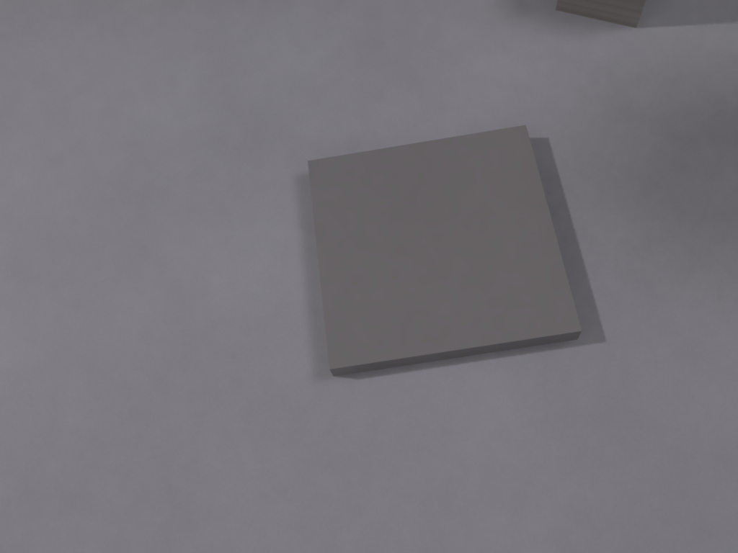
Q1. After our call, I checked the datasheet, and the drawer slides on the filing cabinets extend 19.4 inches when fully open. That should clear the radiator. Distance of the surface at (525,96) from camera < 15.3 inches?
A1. yep

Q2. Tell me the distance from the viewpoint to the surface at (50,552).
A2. 7.9 inches

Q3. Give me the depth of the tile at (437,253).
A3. 8.6 inches

